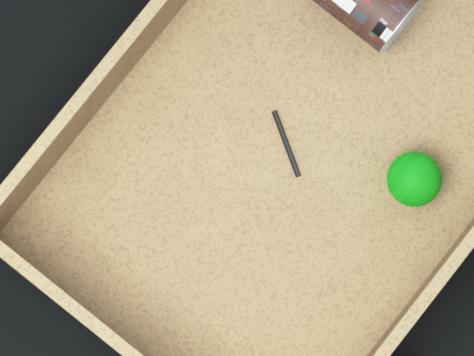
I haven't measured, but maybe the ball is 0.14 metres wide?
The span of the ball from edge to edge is 0.06 metres.
